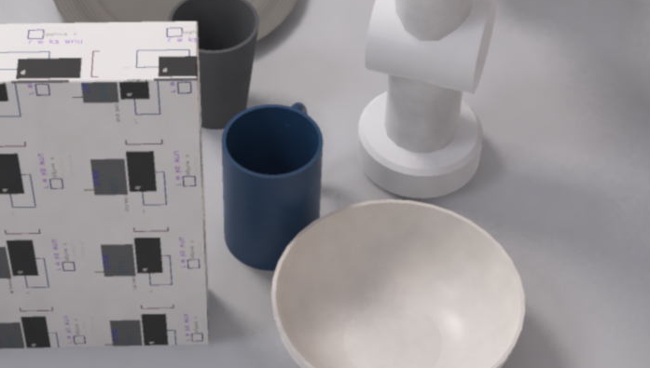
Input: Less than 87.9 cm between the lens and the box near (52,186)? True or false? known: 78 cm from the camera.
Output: true
